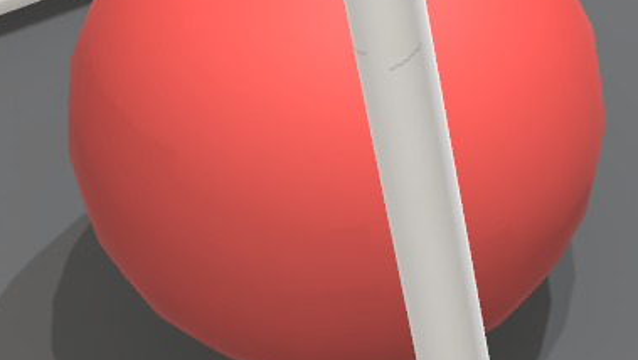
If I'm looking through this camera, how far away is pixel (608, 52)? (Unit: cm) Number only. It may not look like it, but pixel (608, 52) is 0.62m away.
62
